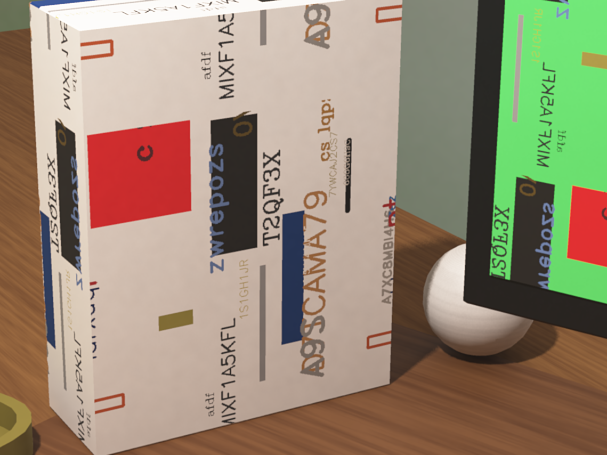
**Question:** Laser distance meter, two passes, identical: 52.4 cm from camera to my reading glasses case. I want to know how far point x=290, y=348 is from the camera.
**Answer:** 72.3 cm

